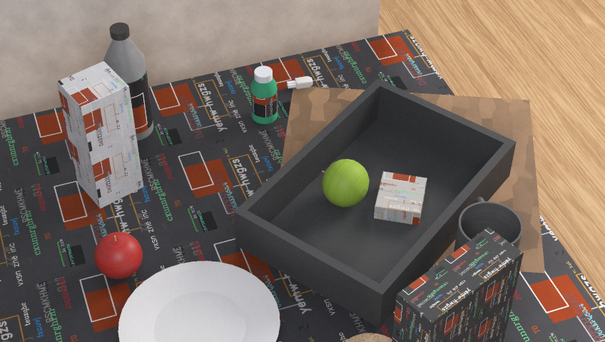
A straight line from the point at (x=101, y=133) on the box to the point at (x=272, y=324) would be 0.38 m long.
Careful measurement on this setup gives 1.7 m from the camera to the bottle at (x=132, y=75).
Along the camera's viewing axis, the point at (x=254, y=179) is 1.73 m out.
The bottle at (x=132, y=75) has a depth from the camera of 1.7 m.
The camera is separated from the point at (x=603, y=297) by 2.58 m.
